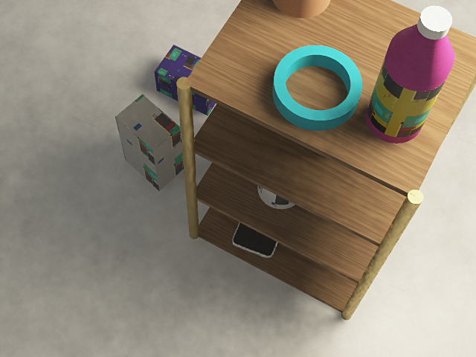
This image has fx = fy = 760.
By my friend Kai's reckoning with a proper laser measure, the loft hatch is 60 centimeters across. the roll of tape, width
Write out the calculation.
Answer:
Depth ≈ 88.3 cm
Edge pixels: (274, 73), (357, 101)
Size in the image = √((357 − 274)² + (101 − 73)²) = 88 px
Real size = depth × size in the image ÷ focal length = 88.3 × 88 ÷ 760 = 10.2 cm
